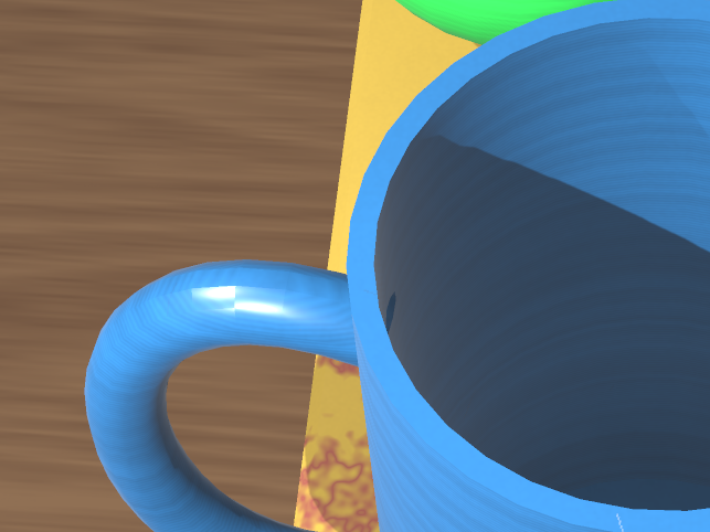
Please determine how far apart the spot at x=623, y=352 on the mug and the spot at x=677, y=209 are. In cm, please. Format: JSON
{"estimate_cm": 3.5}
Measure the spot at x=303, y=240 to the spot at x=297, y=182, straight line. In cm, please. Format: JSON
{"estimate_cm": 3}
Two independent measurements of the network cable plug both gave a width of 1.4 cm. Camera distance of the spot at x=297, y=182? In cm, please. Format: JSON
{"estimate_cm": 130.4}
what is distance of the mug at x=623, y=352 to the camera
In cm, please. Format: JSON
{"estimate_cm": 40.4}
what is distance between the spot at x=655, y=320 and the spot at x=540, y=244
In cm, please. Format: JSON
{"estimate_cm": 2.8}
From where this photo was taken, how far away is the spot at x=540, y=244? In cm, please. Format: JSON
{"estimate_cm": 37.6}
